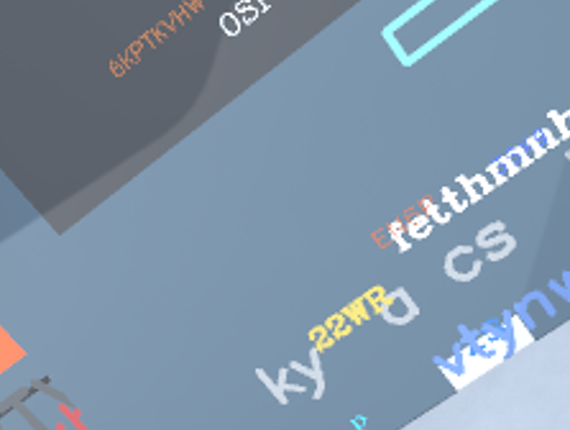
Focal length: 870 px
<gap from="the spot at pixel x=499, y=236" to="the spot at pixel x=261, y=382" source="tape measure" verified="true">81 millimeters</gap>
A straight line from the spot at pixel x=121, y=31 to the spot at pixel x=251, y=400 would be 116 millimeters long.
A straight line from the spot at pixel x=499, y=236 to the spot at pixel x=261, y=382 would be 81 millimeters long.
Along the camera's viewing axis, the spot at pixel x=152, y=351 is 256 millimeters out.
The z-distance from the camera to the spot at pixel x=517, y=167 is 254 millimeters.
